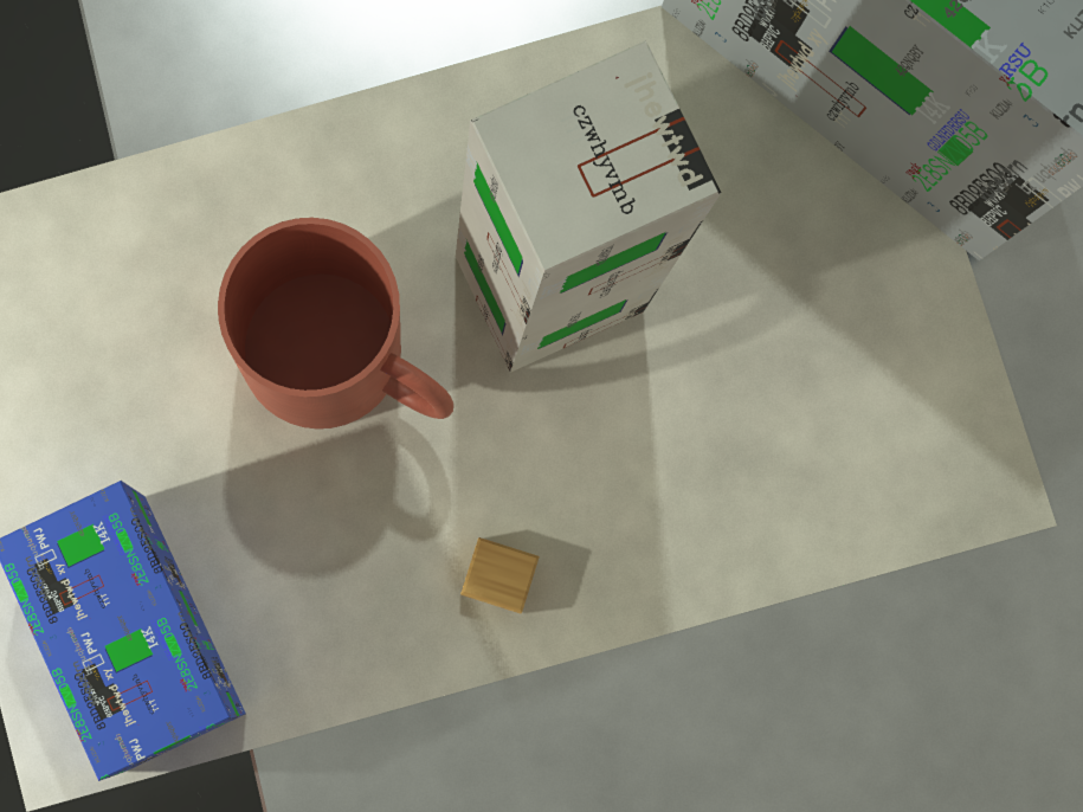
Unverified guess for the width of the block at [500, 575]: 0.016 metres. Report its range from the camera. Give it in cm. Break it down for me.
Real size ≈ 3.1 cm
Edges: (469, 565), (529, 584)
Size in the image = sqrt((529 - 469)^2 + (584 - 565)^2) = 63 px
Focal length ≈ 1730 px
Distance from the camera = focal length * real size / size in the image = 1730 * 3.1 / 63 = 85.1 cm
